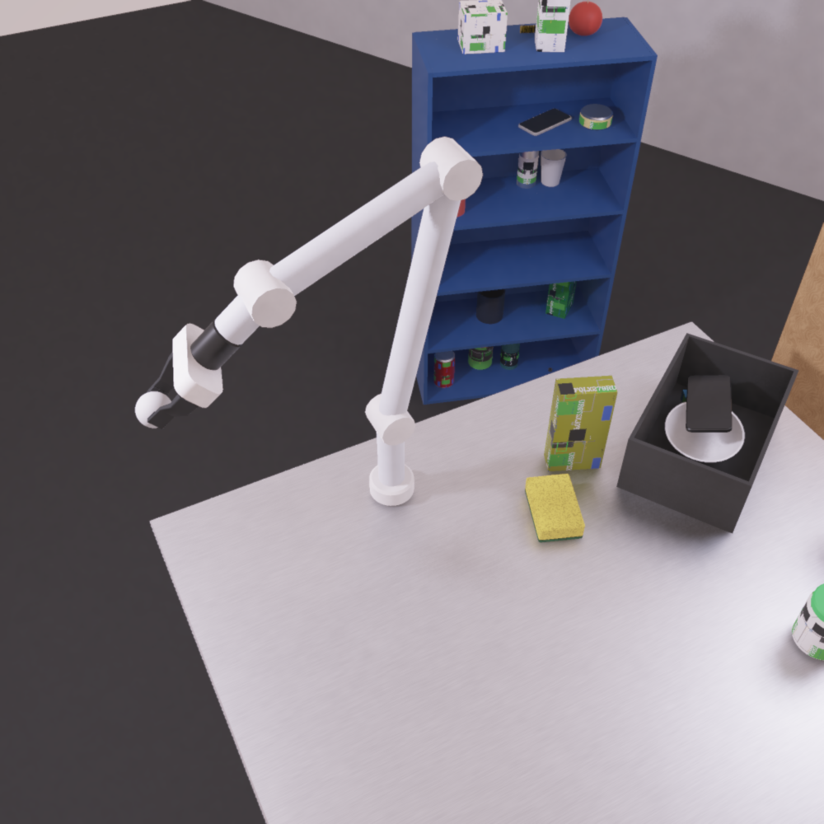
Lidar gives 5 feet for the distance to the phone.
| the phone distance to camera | 5 feet. |
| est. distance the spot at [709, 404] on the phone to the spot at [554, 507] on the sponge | 1 foot. |
